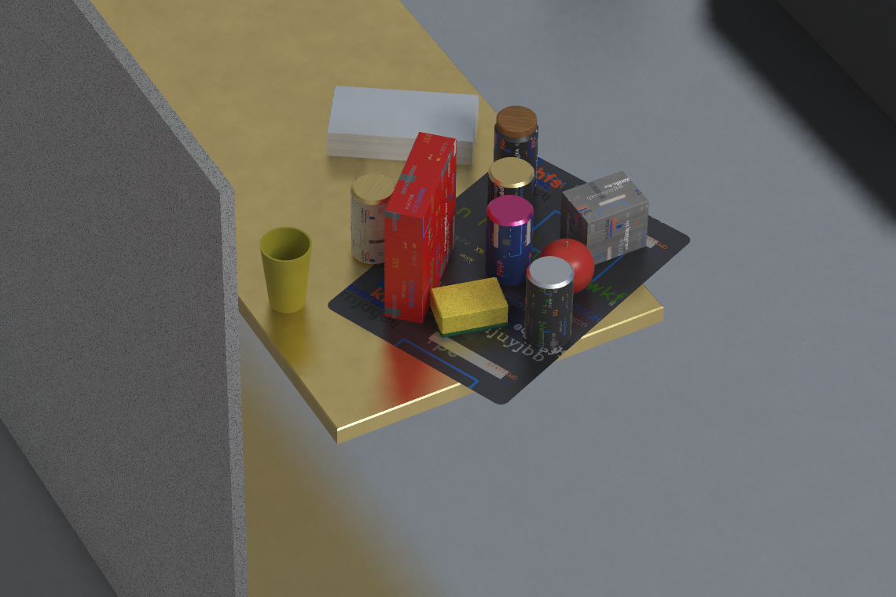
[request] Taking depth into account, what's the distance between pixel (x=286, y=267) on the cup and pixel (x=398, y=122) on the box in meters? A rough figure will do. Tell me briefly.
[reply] Straight-line distance, pixel (x=286, y=267) on the cup to pixel (x=398, y=122) on the box: 0.4 metres.
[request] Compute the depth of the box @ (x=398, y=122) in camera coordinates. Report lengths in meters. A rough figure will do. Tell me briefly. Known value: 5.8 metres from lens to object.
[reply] The range from the camera to the box @ (x=398, y=122) is 5.8 metres.
